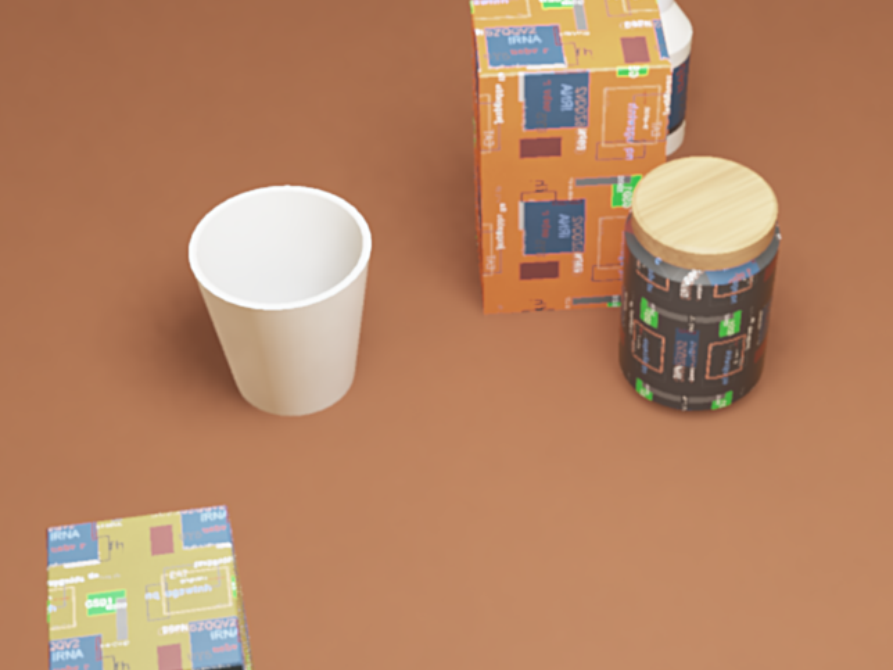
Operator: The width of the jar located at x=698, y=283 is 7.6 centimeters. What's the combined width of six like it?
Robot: 45.6 centimeters.
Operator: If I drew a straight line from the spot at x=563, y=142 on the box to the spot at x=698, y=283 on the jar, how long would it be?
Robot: 10.6 centimeters.
